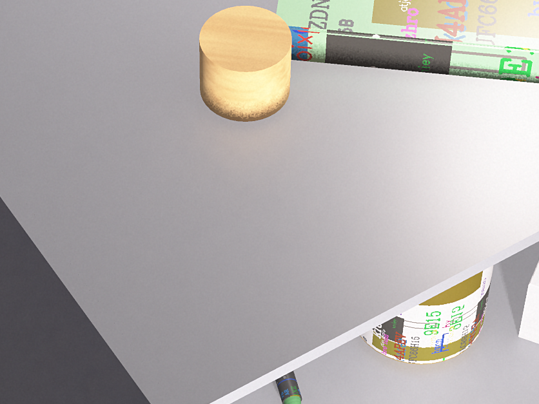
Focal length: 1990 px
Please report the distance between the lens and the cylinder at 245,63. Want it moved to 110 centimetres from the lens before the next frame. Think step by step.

True size: about 3.7 cm
Endpoints: (199, 63), (290, 63)
Size in the image = 290 - 199 = 91 px
Depth = focal length * true size / size in the image = 1990 * 3.7 / 91 = 80.9 cm
